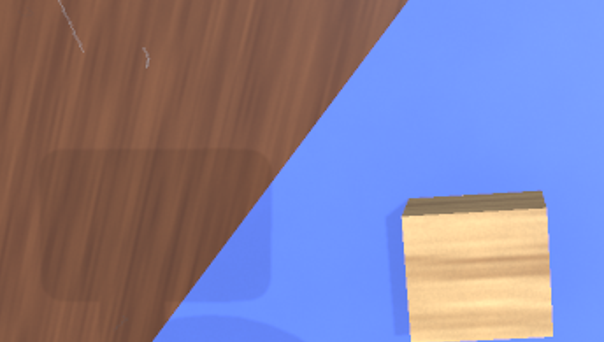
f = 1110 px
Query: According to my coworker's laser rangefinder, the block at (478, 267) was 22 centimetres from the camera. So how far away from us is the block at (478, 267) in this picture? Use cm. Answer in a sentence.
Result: Measured from the camera, the block at (478, 267) is 22 centimetres away.
